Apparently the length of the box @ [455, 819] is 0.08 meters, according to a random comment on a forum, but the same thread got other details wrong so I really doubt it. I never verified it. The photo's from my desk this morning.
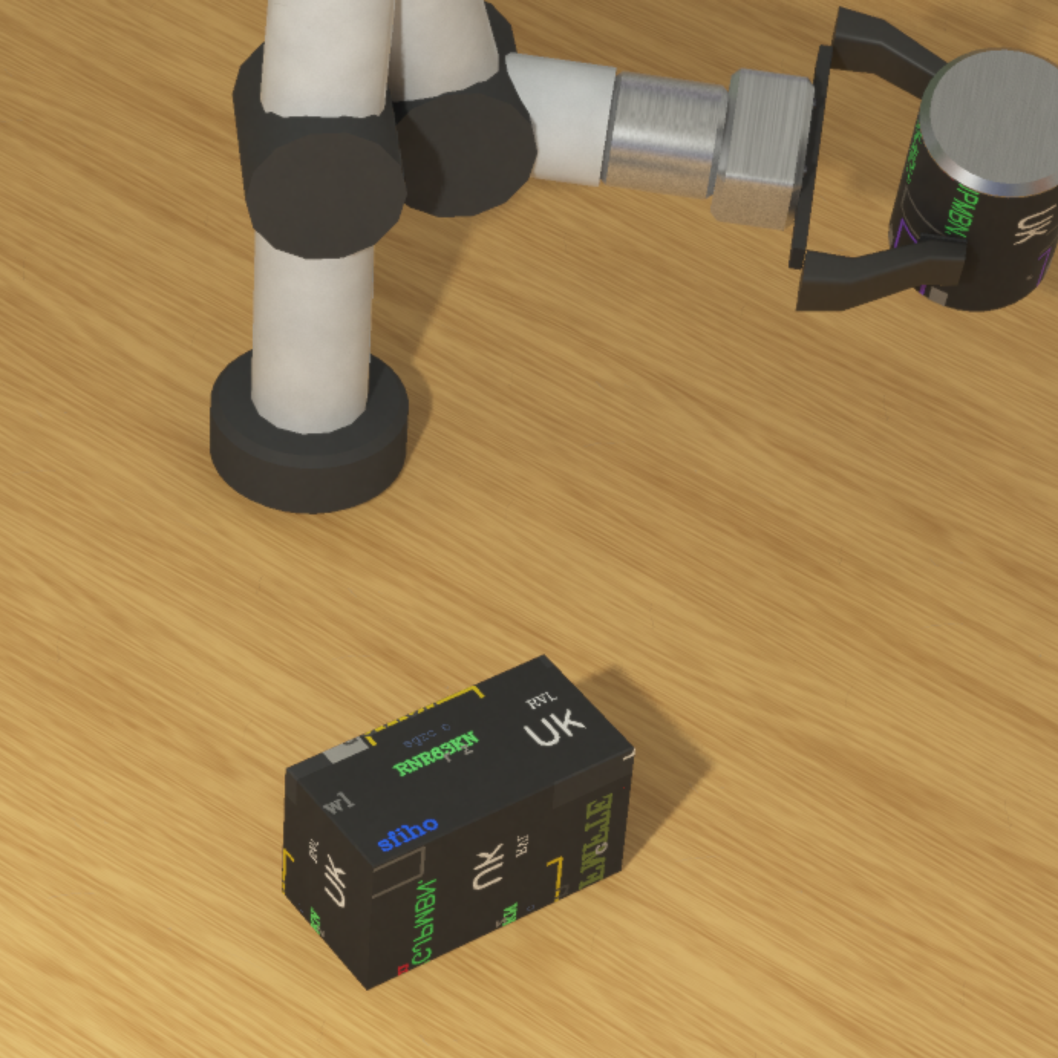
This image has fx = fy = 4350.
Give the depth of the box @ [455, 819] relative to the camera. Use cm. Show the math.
True size ~ 15.3 cm
Edges: (287, 898), (625, 738)
Apparent size = sqrt((625 - 287)**2 + (898 - 738)**2) = 374 px
Depth = focal length * true size / apparent size = 4350 * 15.3 / 374 = 178.0 cm
